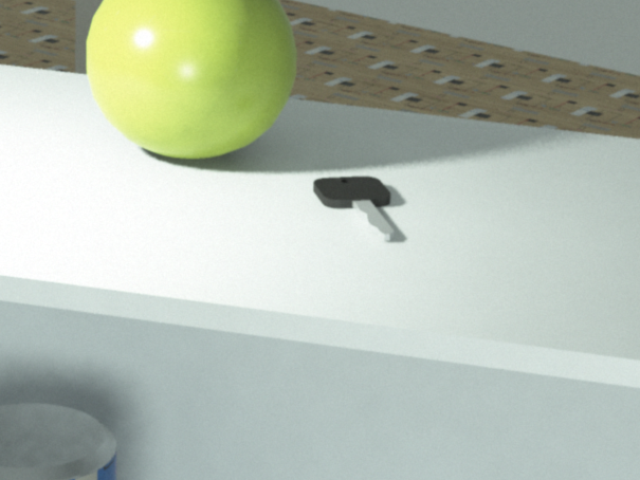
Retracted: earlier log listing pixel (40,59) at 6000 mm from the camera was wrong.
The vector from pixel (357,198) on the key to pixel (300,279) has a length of 73 mm.
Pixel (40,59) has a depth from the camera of 5938 mm.
